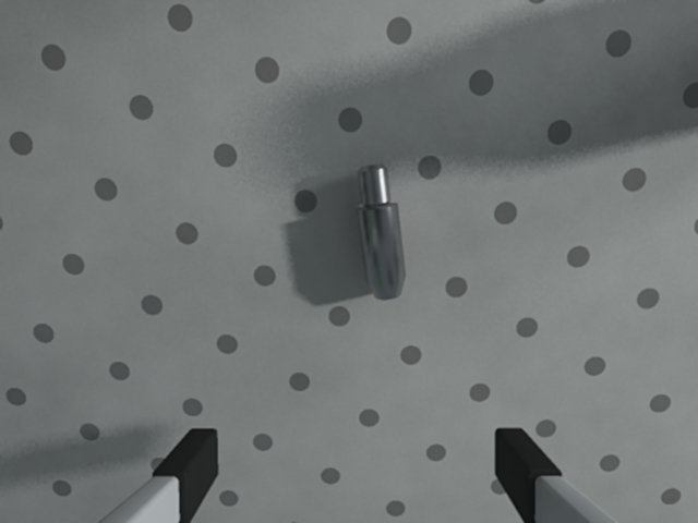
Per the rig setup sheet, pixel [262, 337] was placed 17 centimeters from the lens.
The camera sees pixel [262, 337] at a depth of 17 centimeters.
